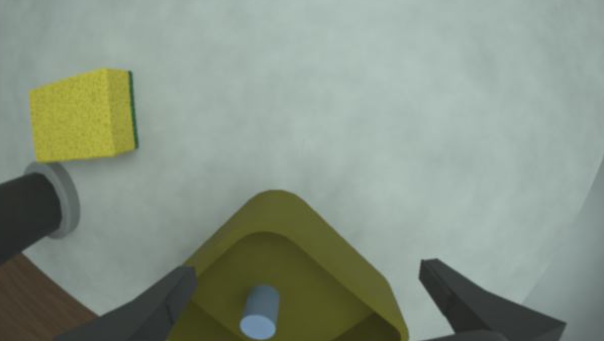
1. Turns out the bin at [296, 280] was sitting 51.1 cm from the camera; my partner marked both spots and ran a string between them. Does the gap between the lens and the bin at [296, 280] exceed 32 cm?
Yep
